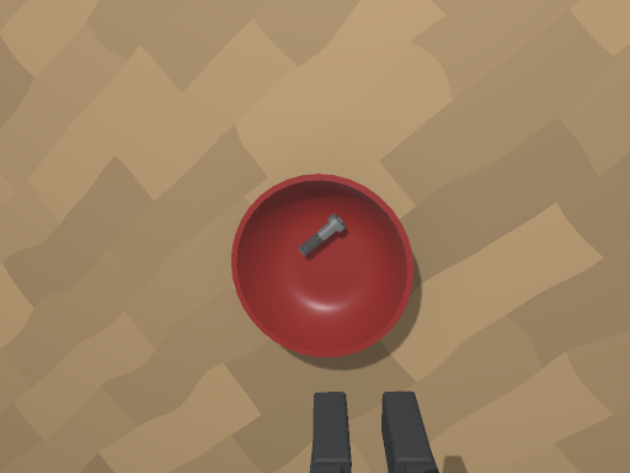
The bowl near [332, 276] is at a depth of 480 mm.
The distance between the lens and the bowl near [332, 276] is 480 mm.
